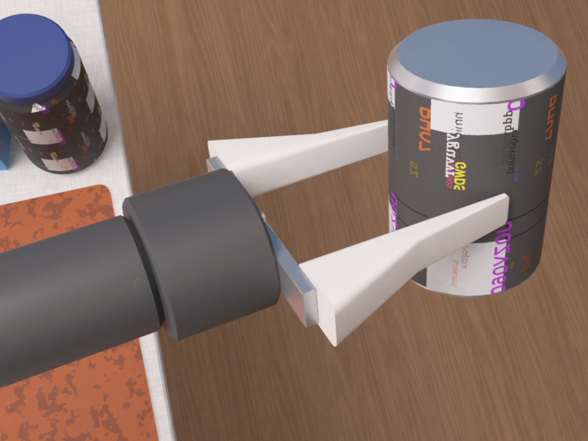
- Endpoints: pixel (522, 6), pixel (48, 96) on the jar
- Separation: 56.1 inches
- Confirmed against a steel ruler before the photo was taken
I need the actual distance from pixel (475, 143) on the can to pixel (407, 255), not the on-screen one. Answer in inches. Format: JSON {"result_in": 2.1}
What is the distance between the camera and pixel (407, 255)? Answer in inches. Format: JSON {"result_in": 12.3}
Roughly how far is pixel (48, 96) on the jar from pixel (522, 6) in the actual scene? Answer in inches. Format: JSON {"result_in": 56.1}
